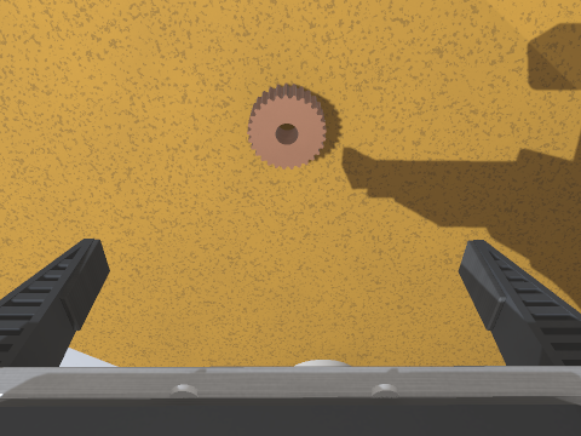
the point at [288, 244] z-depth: 32.7 cm
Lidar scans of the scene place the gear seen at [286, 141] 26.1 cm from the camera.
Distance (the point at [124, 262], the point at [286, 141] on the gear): 17.2 cm
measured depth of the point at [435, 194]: 30.2 cm
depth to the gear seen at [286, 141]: 26.1 cm
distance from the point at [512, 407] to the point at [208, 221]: 26.8 cm
